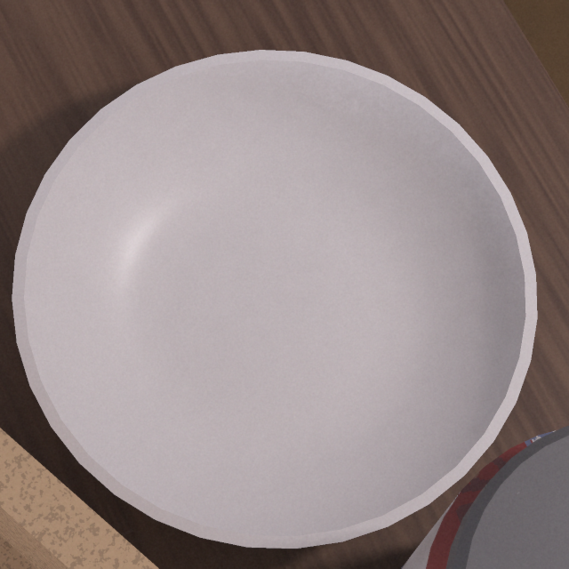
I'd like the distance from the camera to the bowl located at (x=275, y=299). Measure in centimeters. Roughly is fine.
Roughly 45cm

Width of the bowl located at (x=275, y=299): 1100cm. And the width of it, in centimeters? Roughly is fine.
That 1100cm doesn't fit this picture. I'd estimate 13cm.

